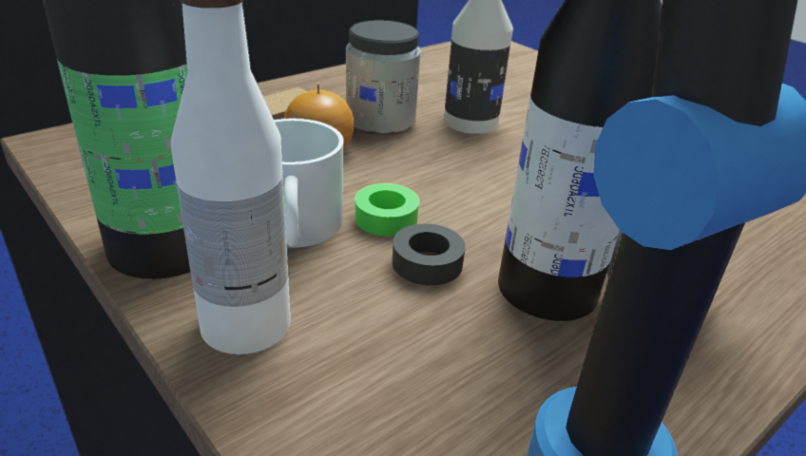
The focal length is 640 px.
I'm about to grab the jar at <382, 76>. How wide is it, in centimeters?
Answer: 7.5
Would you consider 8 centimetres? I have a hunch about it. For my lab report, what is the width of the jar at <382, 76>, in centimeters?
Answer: 7.5
